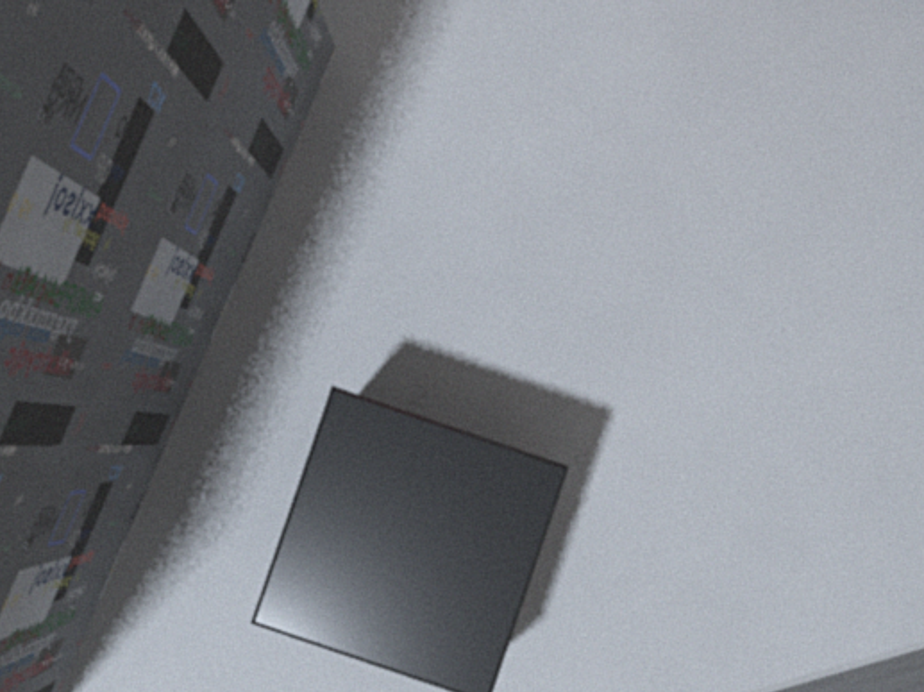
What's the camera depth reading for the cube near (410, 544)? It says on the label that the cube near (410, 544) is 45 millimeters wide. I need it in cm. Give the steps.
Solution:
Actual size ≈ 4.5 cm, as given
Edge pixels: (292, 505), (527, 585)
Apparent size = sqrt((527 - 292)^2 + (585 - 505)^2) = 248 px
Focal length ≈ 1260 px
Distance = focal length * actual size / apparent size = 1260 * 4.5 / 248 = 22.9 cm
